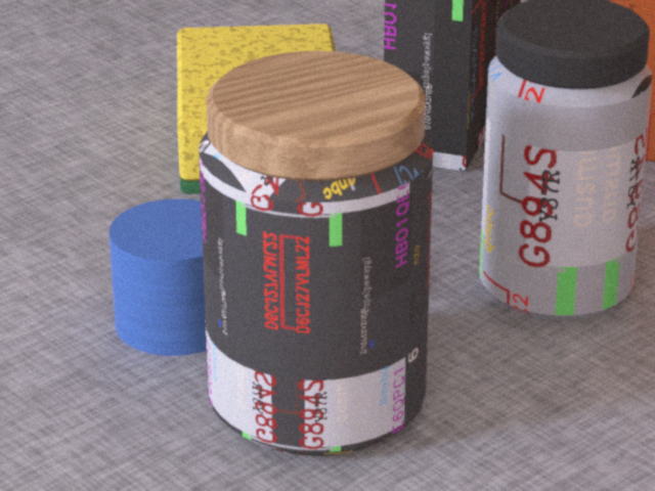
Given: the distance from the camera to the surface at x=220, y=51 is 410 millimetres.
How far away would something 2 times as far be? Going by the figure you gave, it's 820 millimetres.
